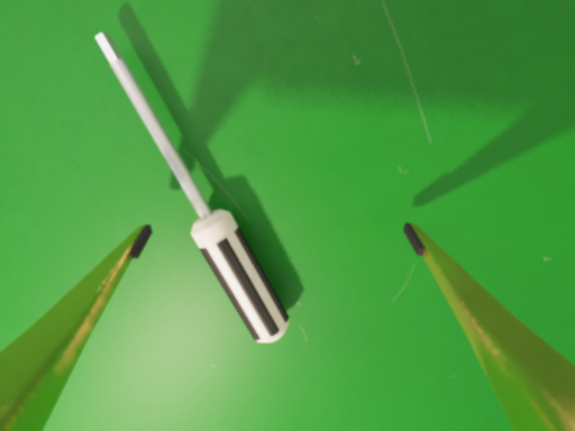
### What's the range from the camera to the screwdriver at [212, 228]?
It's 12.7 centimeters away.

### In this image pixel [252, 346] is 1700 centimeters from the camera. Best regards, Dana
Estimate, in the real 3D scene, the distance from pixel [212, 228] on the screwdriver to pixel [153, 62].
I'd say 7.1 centimeters.

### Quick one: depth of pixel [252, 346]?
That 1700 centimeters doesn't fit this picture. I'd estimate 16.7 centimeters.

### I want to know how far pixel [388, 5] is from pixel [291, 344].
It comes to 15.8 centimeters.

